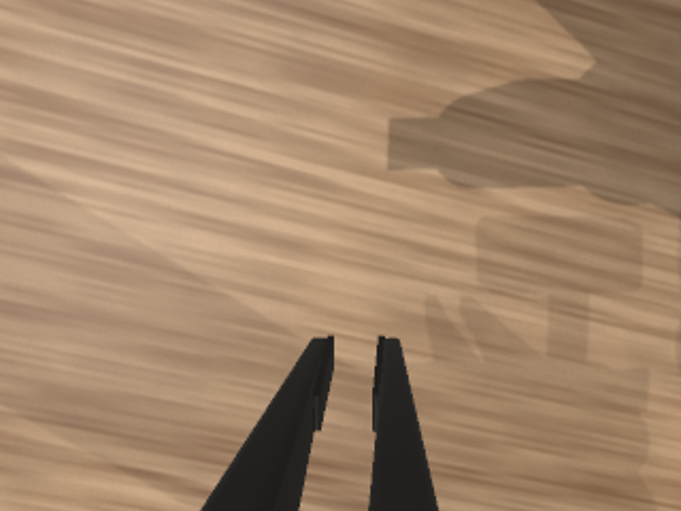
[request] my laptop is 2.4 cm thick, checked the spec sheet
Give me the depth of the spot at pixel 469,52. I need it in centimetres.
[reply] 26.1 cm.
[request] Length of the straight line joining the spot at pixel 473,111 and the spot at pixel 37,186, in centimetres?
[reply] 16 cm.
